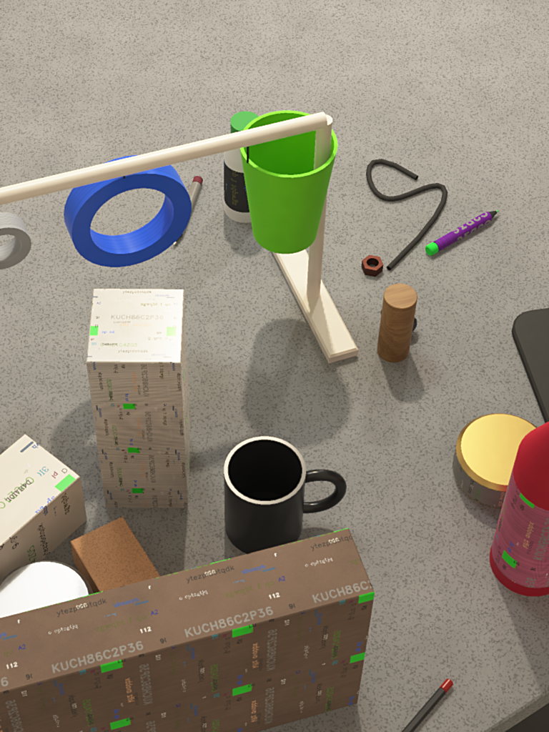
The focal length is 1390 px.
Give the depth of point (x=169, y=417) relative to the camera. 112 cm
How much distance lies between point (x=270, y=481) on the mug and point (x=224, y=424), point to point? 9 cm
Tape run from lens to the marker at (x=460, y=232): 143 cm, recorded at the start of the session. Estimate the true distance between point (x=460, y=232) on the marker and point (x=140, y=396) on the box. 47 cm
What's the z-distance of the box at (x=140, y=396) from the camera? 110 cm
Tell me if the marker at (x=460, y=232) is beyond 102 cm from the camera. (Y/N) Y
